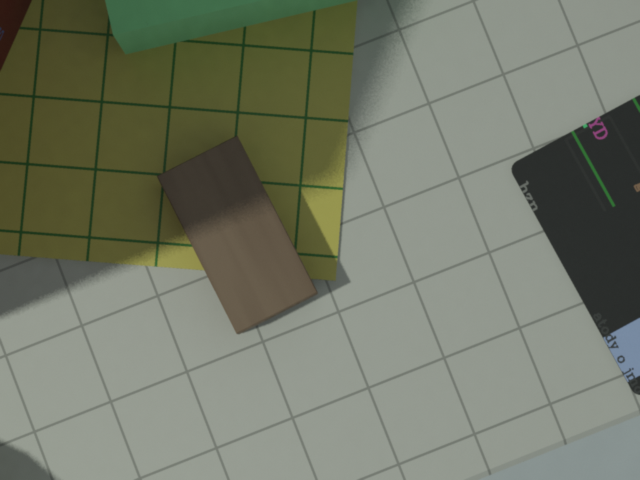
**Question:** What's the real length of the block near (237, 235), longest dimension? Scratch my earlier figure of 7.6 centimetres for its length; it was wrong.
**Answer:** 5.6 centimetres

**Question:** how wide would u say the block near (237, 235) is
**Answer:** 2.9 centimetres

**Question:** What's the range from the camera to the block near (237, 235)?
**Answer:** 46.6 centimetres

